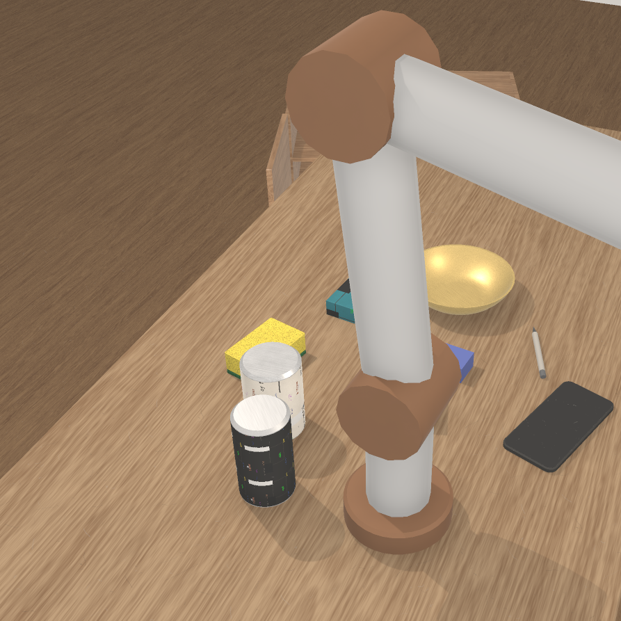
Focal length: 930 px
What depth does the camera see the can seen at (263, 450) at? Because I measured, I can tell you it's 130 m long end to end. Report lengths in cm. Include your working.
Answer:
130 m can't be right, so I'll go by the picture.
True span: about 13.1 cm
Opposite edges: (258, 395), (267, 506)
Span in the image = sqrt((267 - 258)^2 + (506 - 395)^2) = 111 px
Distance from the camera = focal length * true span / span in the image = 930 * 13.1 / 111 = 109.8 cm
